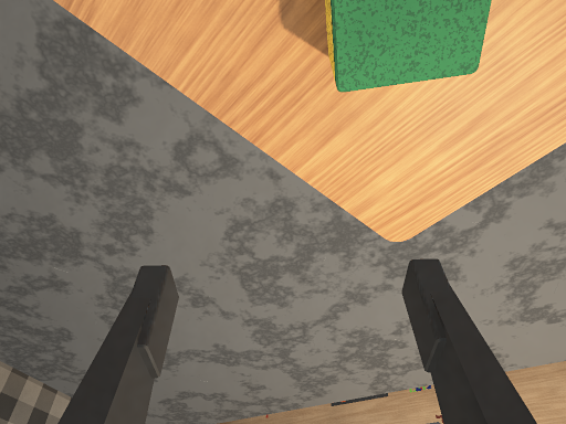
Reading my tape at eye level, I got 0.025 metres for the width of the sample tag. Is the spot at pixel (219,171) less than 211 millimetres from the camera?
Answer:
No.
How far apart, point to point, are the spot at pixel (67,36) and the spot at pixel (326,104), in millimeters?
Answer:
Approx. 133 millimetres.
